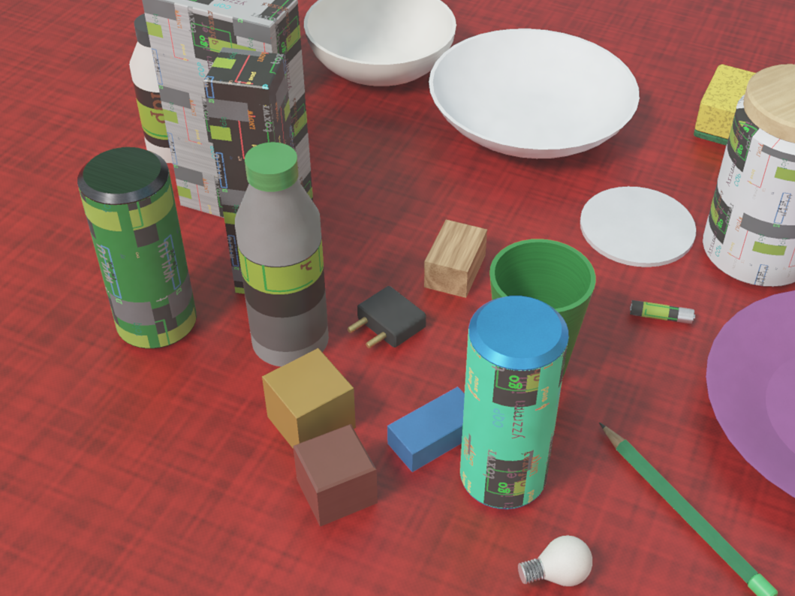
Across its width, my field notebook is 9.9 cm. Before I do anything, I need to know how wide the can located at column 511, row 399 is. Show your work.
Depth ≈ 59.4 cm
Endpoints: (465, 399), (558, 405)
Span in pixels = √((558 − 465)² + (405 − 399)²) = 93 px
Focal length ≈ 1090 px
Physical span = depth × span in pixels ÷ focal length = 59.4 × 93 ÷ 1090 = 5.1 cm
